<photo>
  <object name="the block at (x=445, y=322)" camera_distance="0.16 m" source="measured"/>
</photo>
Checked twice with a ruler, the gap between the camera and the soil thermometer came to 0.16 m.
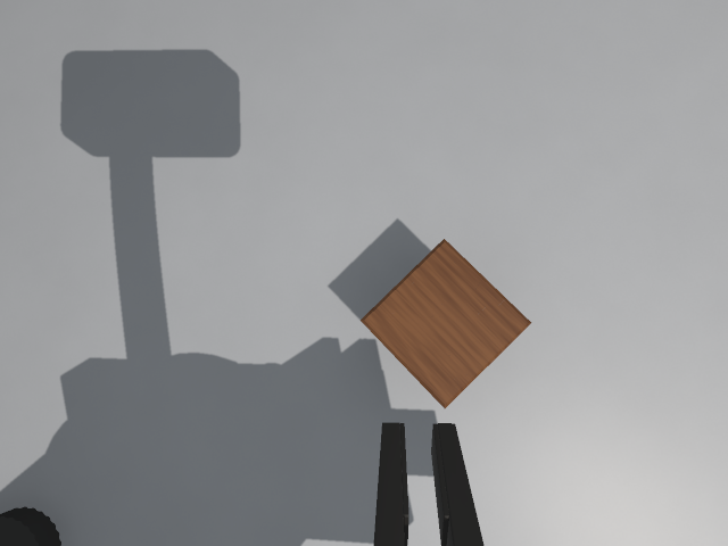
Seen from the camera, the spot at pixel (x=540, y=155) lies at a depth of 0.205 m.
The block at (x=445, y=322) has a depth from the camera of 0.16 m.
